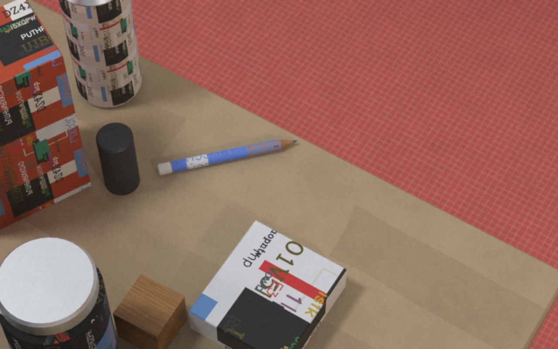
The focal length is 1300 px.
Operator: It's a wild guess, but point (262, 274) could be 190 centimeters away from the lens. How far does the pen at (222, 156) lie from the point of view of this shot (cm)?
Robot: 102.2 centimeters
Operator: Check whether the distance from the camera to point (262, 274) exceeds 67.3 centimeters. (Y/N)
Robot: Y
